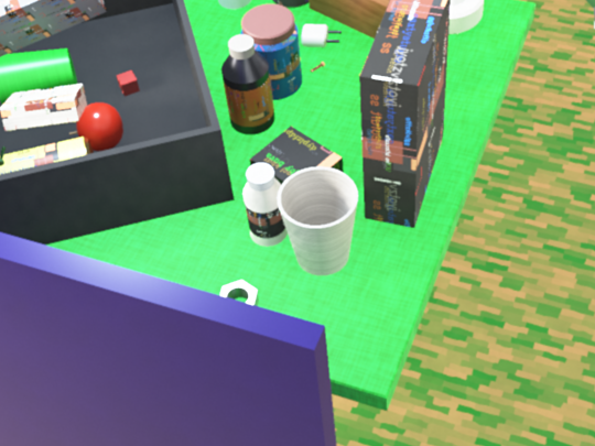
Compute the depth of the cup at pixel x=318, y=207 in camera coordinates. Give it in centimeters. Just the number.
112.6

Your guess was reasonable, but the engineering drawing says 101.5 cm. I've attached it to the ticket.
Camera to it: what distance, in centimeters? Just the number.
101.5

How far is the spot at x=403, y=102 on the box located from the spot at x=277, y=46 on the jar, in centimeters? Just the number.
25.3

